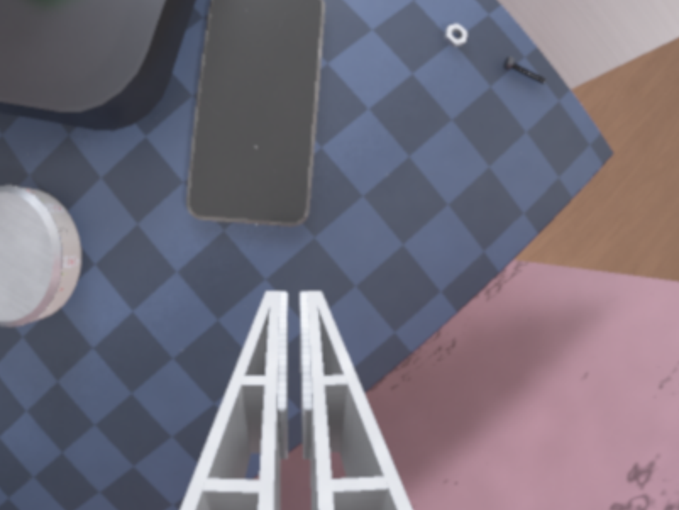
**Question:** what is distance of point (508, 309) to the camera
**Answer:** roughly 22.1 inches

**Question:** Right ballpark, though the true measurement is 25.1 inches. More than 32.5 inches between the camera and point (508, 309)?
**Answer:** no

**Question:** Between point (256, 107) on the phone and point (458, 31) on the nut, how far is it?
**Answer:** roughly 6.4 inches

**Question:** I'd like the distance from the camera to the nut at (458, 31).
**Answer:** roughly 12.6 inches

